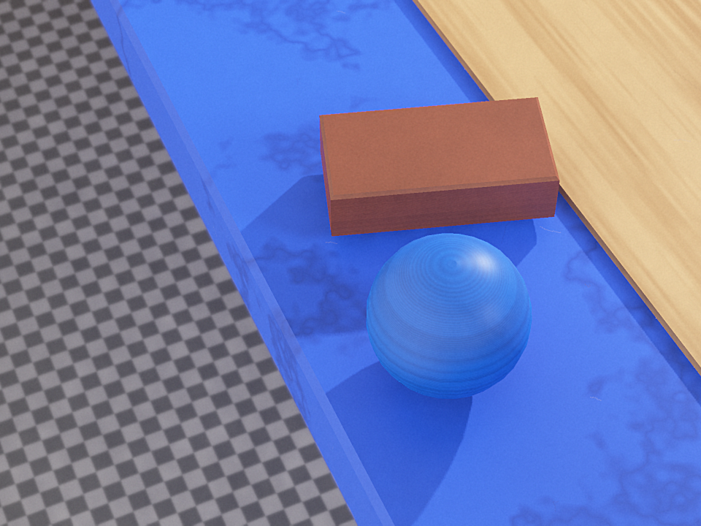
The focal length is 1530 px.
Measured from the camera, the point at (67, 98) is 1483 millimeters away.
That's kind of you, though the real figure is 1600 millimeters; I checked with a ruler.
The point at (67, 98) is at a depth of 1600 millimeters.
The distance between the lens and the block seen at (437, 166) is 432 millimeters.
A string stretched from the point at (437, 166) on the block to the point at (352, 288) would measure 42 millimeters.
